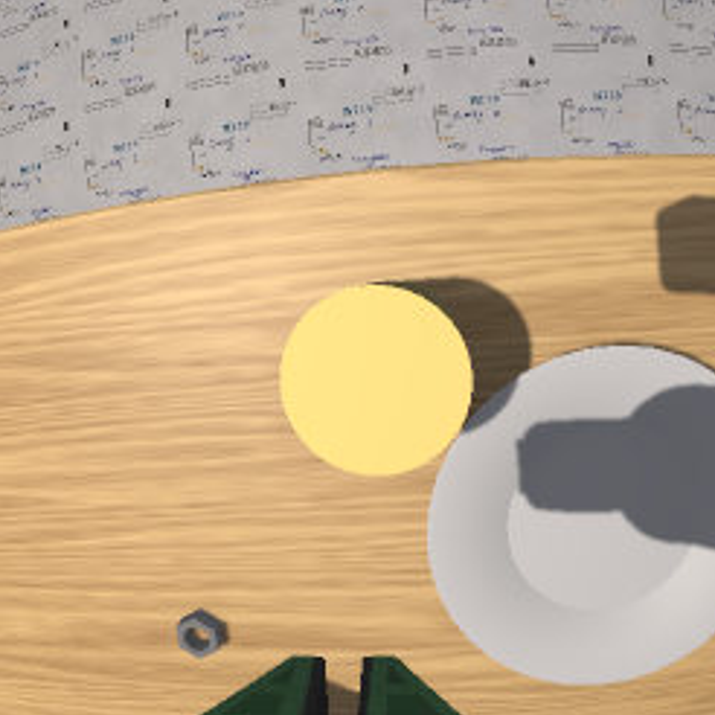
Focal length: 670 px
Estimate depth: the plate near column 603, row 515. About 261 millimetres
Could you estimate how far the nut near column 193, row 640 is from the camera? About 291 millimetres
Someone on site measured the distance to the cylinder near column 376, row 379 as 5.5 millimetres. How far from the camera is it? That 5.5 millimetres doesn't fit this picture. I'd estimate 198 millimetres.
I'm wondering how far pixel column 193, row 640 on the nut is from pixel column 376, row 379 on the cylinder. About 177 millimetres
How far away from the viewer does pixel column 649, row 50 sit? About 950 millimetres
